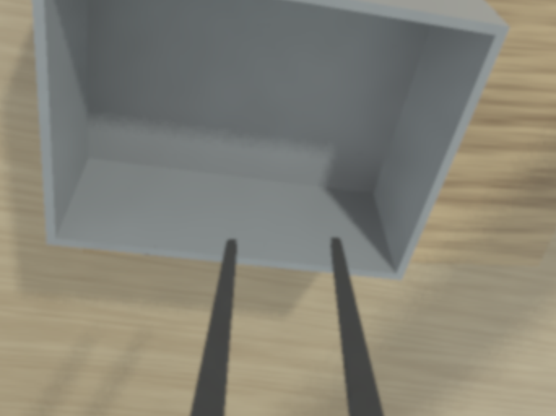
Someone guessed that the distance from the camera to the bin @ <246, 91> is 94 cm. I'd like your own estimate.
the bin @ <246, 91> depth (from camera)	26 cm
